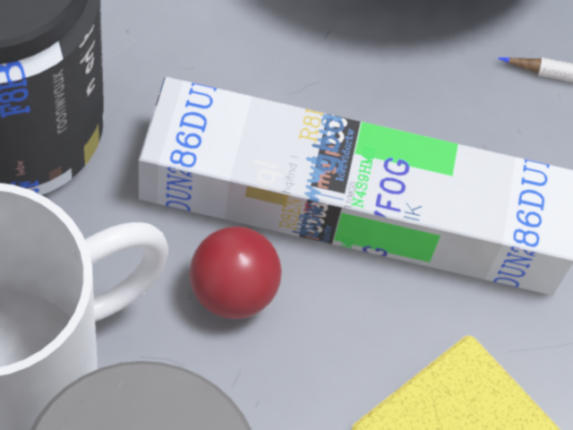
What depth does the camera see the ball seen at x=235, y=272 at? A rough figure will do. 0.59 m
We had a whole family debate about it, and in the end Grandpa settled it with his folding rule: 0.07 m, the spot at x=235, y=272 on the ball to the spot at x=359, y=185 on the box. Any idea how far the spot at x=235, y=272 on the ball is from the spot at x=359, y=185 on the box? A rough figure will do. 0.07 m
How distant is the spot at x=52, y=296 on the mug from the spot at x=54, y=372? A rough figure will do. 0.09 m
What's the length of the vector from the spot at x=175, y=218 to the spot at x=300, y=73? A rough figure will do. 0.1 m
